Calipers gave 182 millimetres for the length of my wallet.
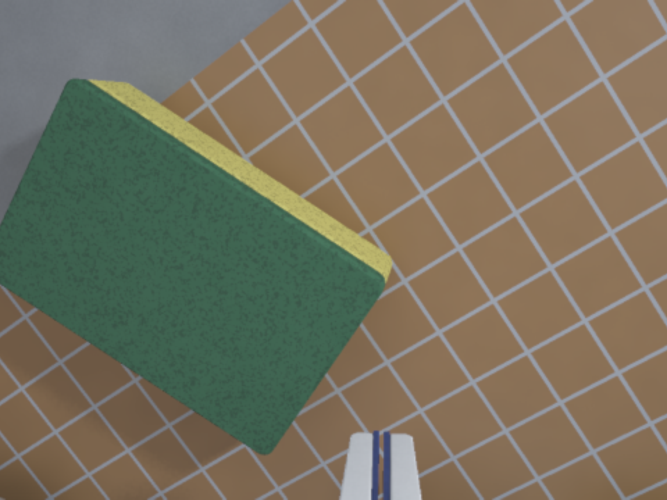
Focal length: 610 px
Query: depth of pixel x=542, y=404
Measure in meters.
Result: 0.188 m
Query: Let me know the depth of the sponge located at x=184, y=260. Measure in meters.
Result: 0.167 m
